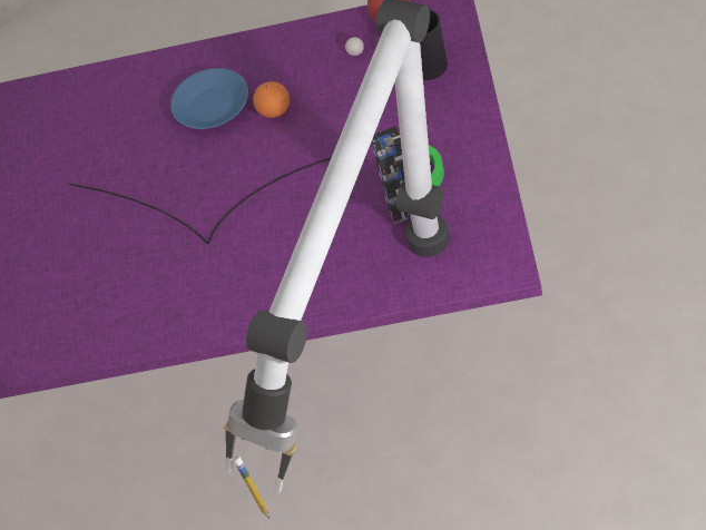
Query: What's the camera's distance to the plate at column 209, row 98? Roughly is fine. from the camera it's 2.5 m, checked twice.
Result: 2.5 m.
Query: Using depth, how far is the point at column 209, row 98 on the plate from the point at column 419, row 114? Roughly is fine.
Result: 0.6 m.
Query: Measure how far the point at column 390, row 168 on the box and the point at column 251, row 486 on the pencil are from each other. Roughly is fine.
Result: 0.6 m.
